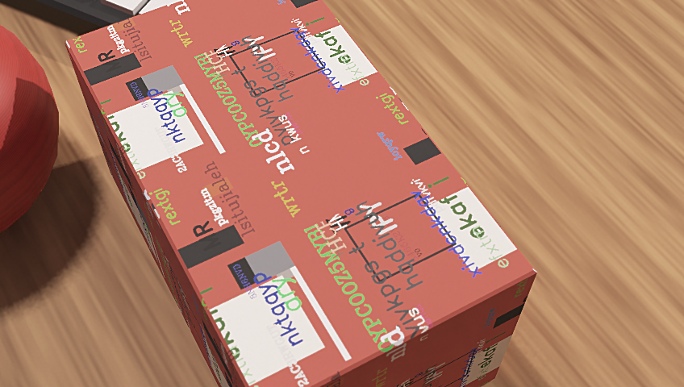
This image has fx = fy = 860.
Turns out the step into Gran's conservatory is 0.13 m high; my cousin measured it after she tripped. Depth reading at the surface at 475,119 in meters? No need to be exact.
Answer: 0.34 m
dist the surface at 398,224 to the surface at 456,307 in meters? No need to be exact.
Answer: 0.03 m
